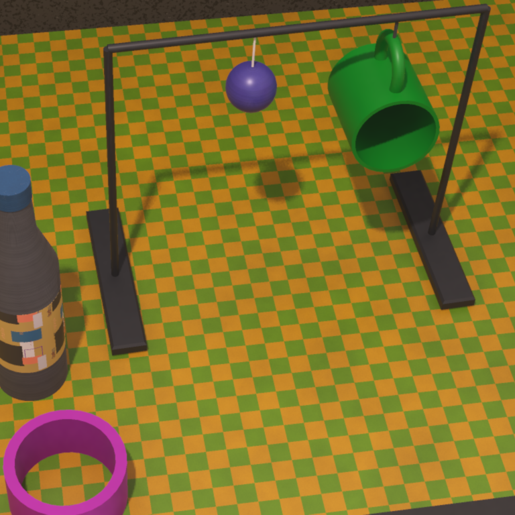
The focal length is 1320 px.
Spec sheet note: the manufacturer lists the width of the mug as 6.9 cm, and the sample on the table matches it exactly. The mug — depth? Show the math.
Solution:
True size = 6.9 cm (as stated)
Edge pixels: (341, 124), (422, 85)
Apparent size = √((422 - 341)² + (124 - 85)²) = 90 px
Depth = focal length · true size / apparent size = 1320 · 6.9 / 90 = 101.2 cm
